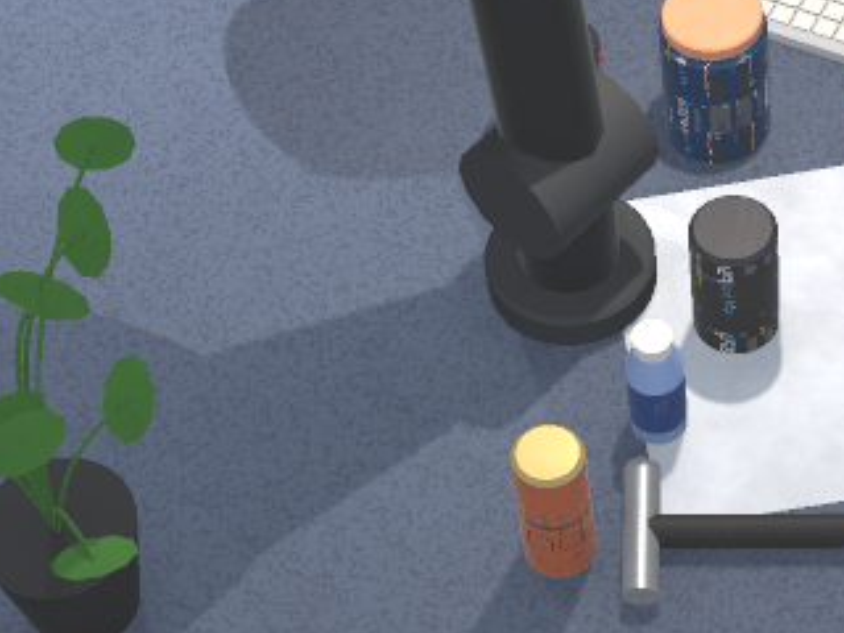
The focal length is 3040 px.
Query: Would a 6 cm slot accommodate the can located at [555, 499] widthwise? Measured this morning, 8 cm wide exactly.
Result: No
